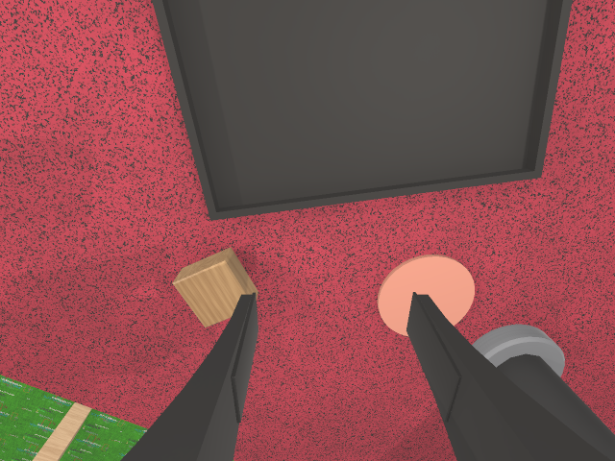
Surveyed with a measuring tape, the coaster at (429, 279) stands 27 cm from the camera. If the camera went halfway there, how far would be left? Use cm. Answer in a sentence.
Going by the figure you gave, it's 13.5 cm.
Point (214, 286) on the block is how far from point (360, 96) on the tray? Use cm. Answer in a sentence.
The distance from point (360, 96) on the tray to point (214, 286) on the block is 17.7 cm.
